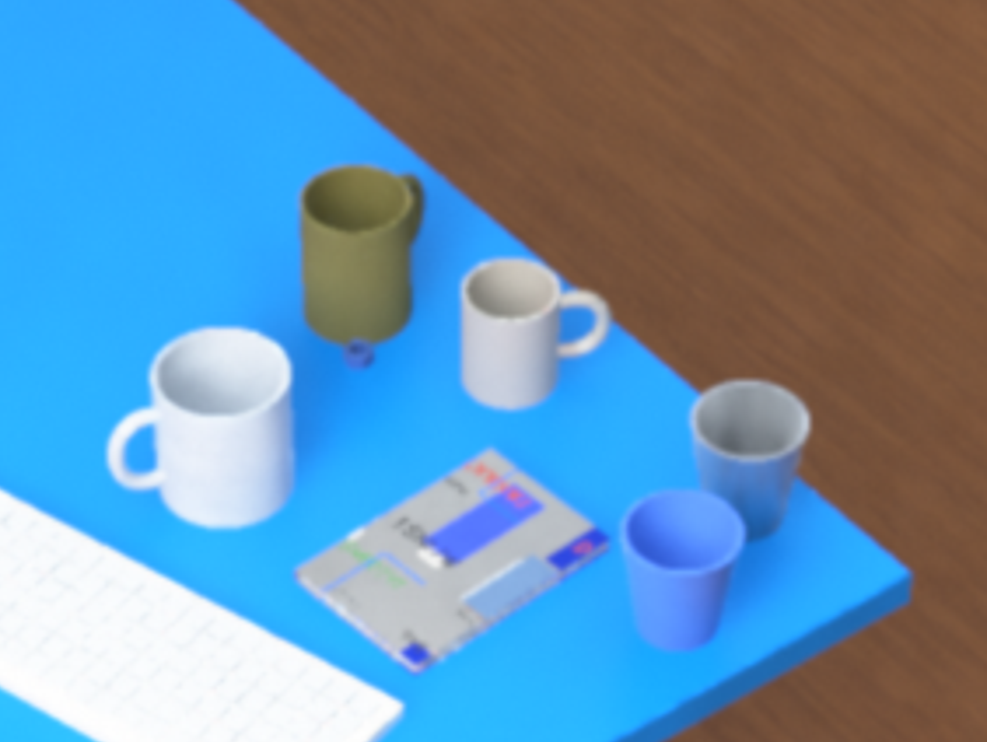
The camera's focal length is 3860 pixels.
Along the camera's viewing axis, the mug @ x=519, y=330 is 2.61 m out.
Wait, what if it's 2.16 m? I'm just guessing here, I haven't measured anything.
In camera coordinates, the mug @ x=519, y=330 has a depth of 2.61 m.
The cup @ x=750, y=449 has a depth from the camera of 2.58 m.
